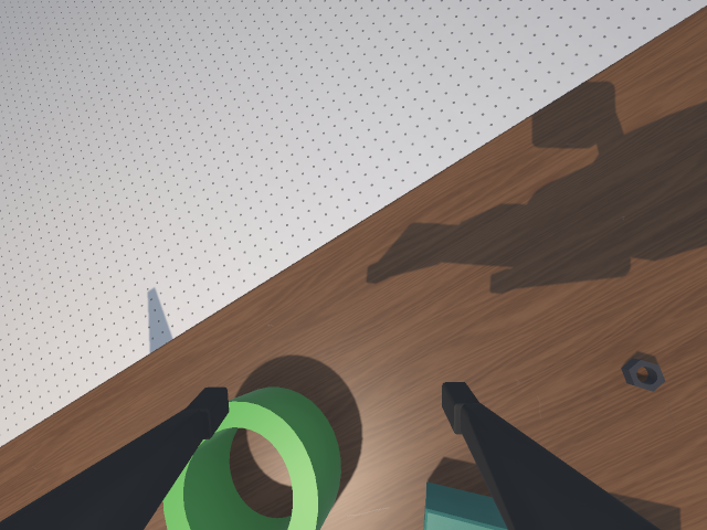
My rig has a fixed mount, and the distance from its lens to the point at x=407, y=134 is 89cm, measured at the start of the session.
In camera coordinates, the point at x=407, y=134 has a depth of 89cm.
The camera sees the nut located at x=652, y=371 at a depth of 17.3cm.
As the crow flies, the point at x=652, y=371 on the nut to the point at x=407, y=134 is 83.6cm.
